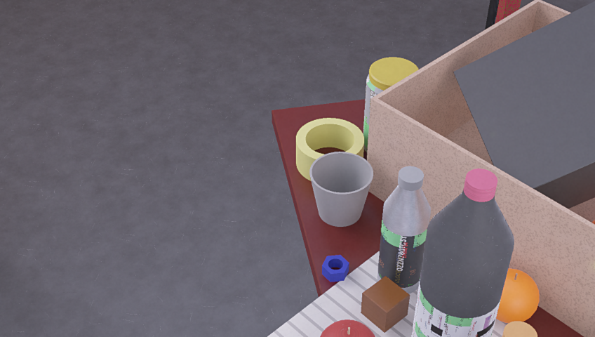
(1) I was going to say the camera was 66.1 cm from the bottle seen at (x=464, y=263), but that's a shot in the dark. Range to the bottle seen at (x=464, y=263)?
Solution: 76.5 cm
